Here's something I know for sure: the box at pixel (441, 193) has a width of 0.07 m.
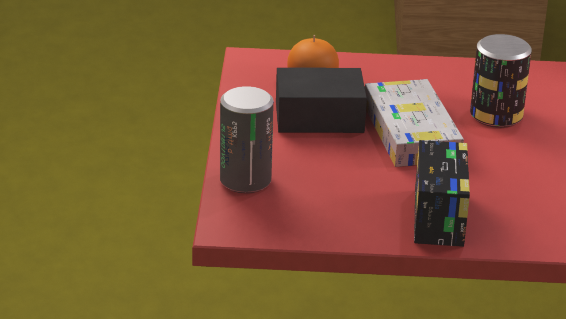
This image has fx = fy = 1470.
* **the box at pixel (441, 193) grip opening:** 0.07 m
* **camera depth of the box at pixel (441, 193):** 1.9 m
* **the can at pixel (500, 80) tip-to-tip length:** 0.14 m
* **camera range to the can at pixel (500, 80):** 2.17 m
